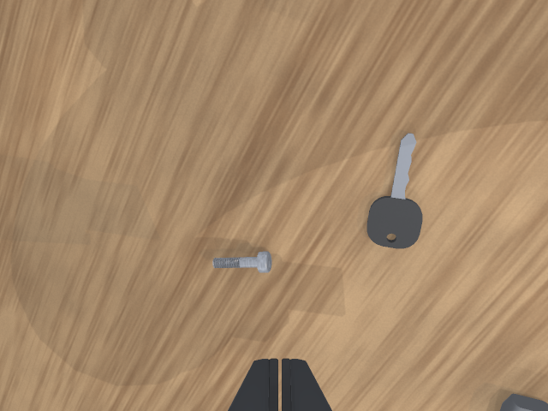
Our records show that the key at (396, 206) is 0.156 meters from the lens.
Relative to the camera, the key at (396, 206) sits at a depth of 0.156 meters.
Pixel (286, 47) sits 0.154 meters from the camera.
